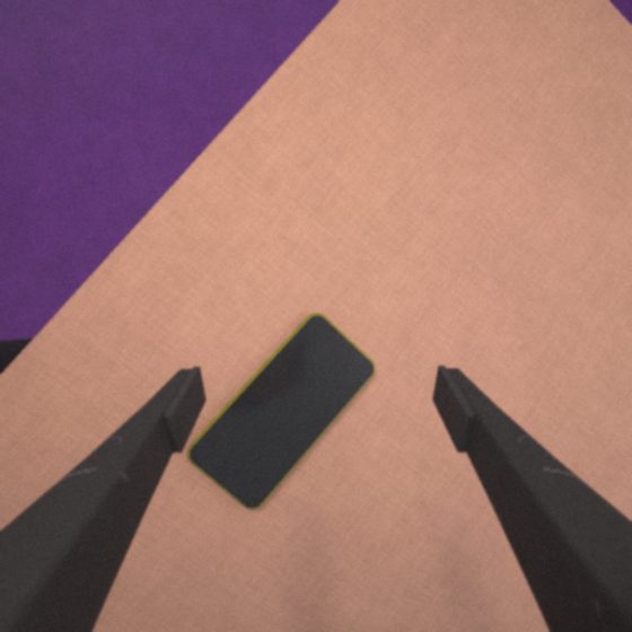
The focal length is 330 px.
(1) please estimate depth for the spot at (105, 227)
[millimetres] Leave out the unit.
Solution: 809
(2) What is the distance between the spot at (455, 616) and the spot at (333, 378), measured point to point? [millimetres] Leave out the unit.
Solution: 223
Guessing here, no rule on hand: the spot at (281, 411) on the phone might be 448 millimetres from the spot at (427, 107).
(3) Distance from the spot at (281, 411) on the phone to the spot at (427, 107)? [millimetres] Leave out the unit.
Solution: 271
